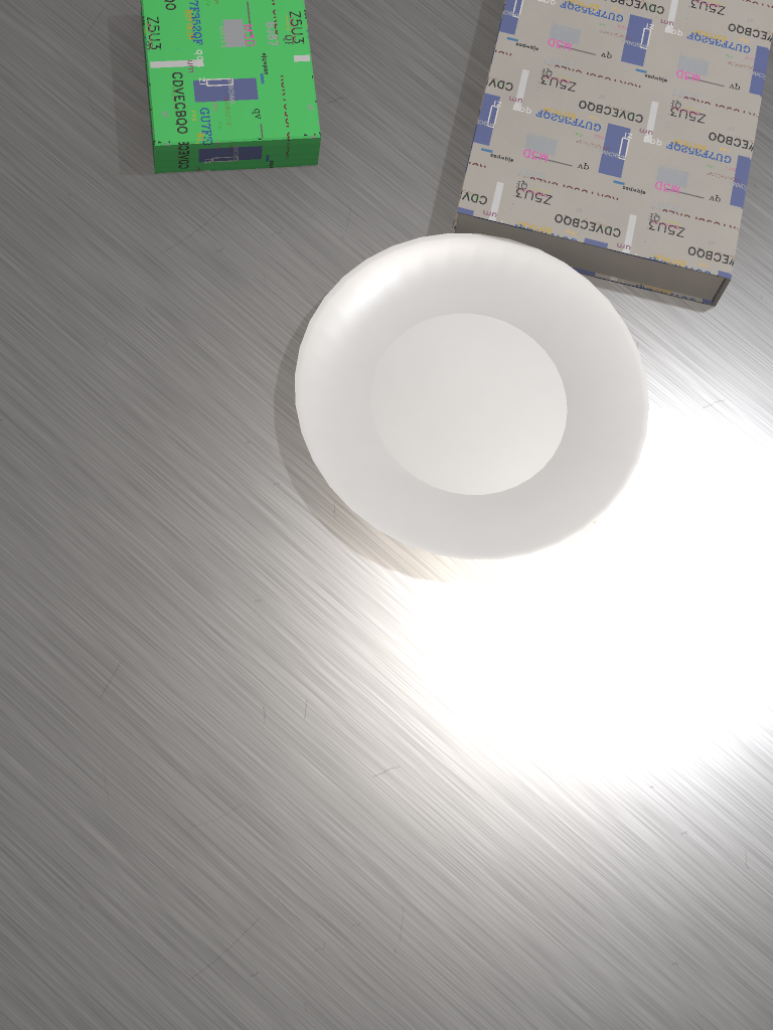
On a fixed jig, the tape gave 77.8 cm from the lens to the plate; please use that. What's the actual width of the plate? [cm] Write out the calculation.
Distance from the camera = 77.8 cm (given)
Edges: (295, 396), (647, 396)
Size in pixels = 647 - 295 = 352 px
Focal length ~ 1870 px
True size = distance from the camera * size in pixels / focal length = 77.8 * 352 / 1870 = 14.6 cm
